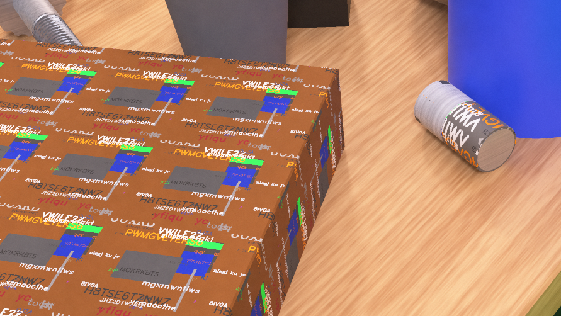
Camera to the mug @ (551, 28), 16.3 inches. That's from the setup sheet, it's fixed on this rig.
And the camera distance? 16.3 inches
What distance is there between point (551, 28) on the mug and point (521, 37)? 0.5 inches
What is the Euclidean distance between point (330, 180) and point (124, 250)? 4.6 inches
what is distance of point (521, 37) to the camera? 16.5 inches
